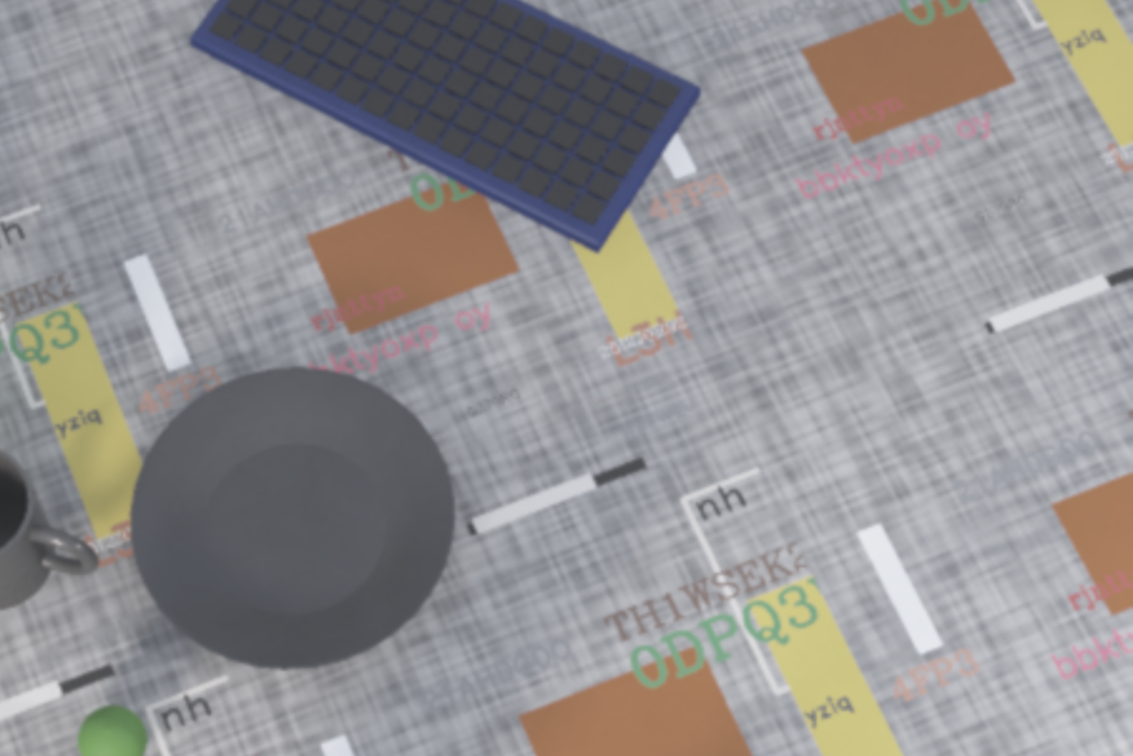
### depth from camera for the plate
That's 1.53 m.

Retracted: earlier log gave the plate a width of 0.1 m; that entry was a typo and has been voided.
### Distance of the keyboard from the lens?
Estimated at 1.62 m.

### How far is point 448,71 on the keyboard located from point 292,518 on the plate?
My estimate is 0.31 m.

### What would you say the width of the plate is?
Around 0.19 m, I'd say.

